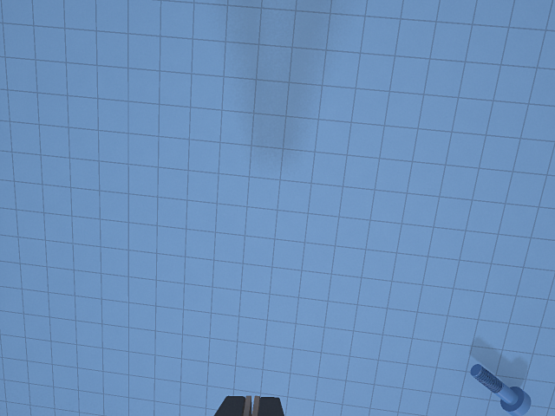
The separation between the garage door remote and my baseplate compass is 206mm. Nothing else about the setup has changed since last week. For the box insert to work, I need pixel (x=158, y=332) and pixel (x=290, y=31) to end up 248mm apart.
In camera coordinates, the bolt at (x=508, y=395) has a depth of 146mm.
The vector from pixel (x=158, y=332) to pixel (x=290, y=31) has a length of 117mm.
